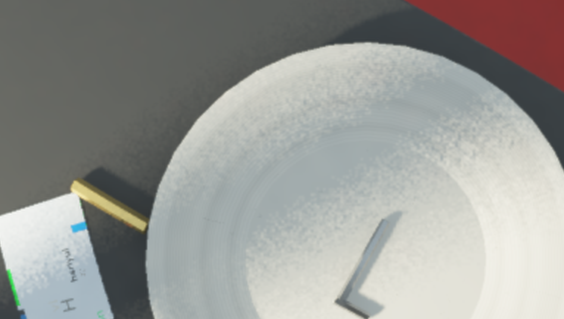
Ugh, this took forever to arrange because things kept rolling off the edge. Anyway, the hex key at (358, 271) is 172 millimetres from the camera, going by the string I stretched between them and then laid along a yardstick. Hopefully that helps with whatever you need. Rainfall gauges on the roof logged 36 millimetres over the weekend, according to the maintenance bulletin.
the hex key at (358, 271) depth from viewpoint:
172 millimetres
